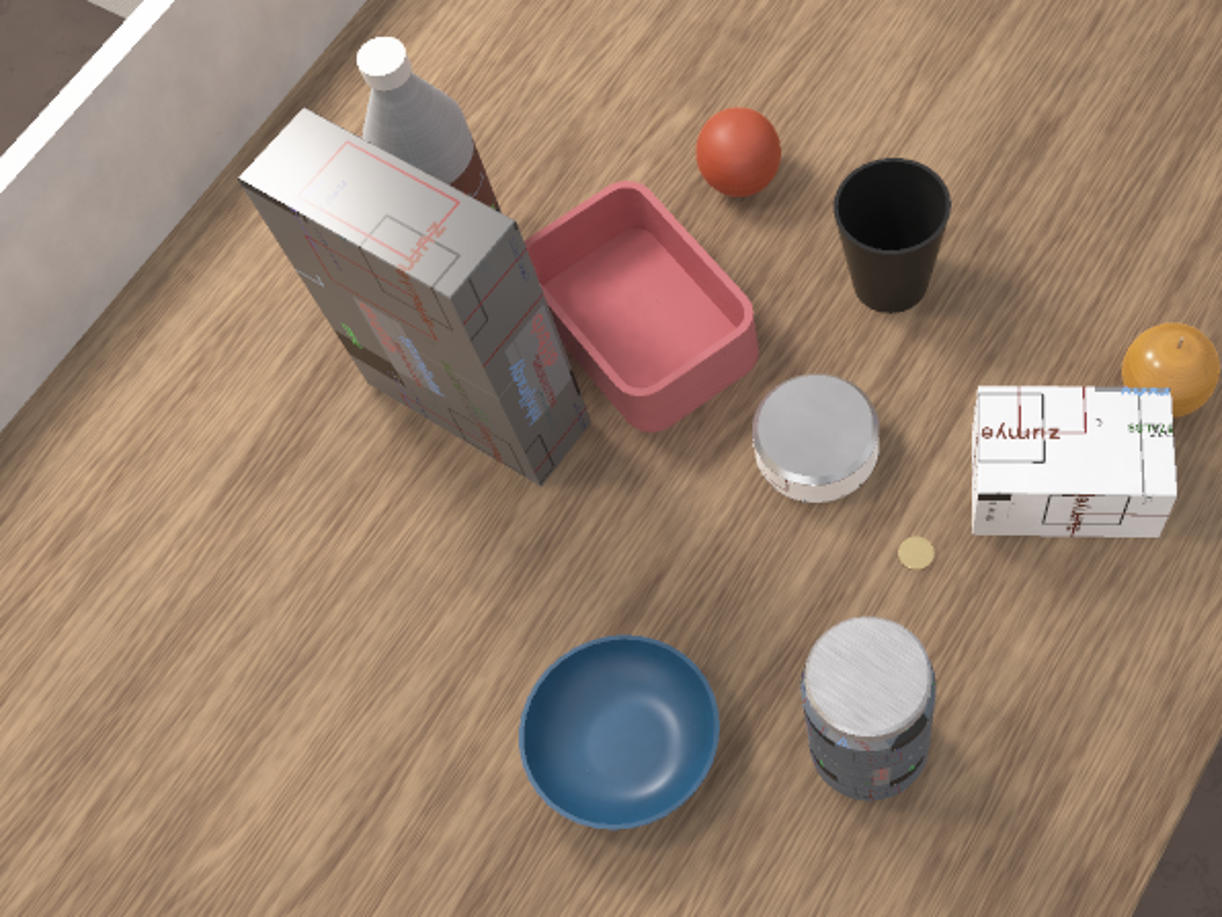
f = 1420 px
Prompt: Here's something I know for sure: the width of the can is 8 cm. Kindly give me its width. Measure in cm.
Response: 8

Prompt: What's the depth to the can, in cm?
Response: 90.9

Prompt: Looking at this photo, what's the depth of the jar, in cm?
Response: 73.8

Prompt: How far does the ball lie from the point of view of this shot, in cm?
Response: 97.3

